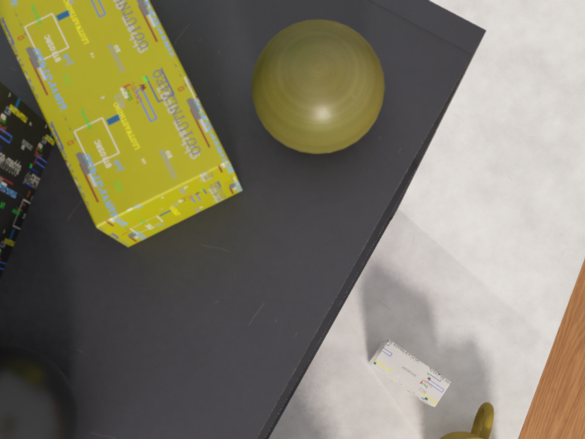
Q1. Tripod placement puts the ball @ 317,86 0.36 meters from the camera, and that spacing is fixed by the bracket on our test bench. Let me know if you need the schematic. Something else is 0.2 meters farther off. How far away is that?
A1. 0.56 meters

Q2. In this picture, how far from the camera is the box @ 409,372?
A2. approximately 0.8 meters

